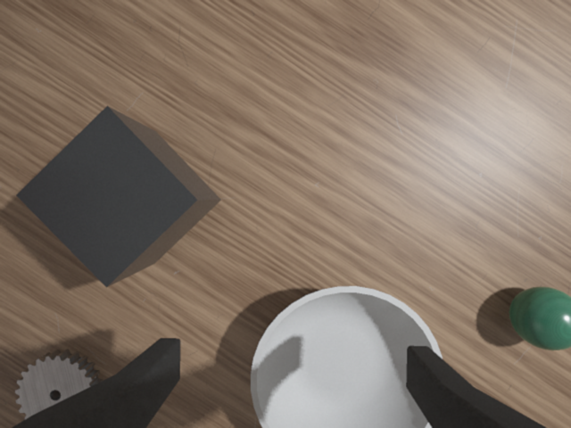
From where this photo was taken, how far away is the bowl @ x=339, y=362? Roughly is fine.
8 inches

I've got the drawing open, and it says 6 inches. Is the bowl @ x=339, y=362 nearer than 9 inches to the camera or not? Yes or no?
yes

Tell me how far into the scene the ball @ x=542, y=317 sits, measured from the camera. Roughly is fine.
5 inches

